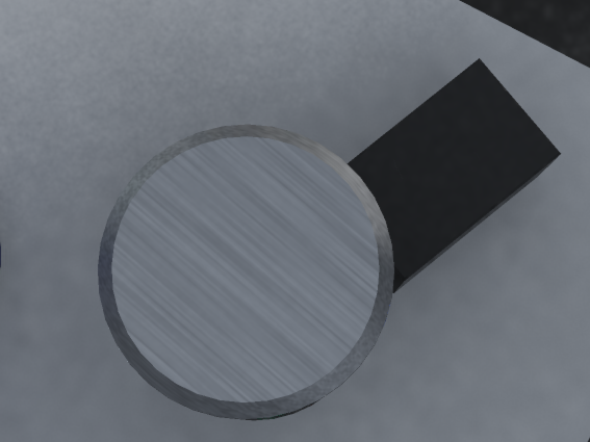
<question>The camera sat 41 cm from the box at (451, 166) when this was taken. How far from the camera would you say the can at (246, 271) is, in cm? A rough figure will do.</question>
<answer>33 cm.</answer>
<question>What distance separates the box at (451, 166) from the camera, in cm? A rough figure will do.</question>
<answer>41 cm.</answer>
